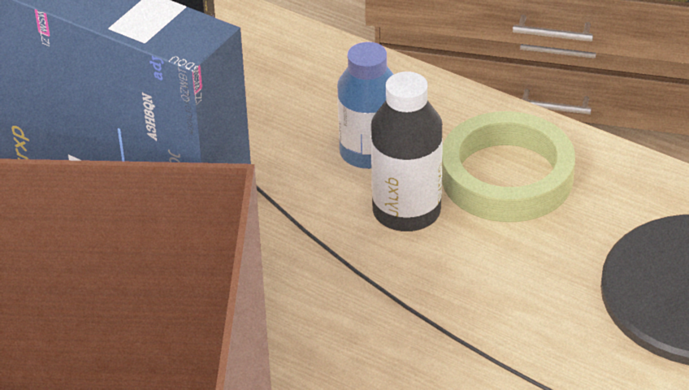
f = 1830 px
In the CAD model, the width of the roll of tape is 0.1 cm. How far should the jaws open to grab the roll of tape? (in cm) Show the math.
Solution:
0.1 cm can't be right, so I'll go by the picture.
Distance ≈ 140.2 cm
Opposite edges: (442, 166), (574, 166)
Apparent size = 574 − 442 = 132 px
Real size = distance × apparent size ÷ focal length = 140.2 × 132 ÷ 1830 = 10.1 cm
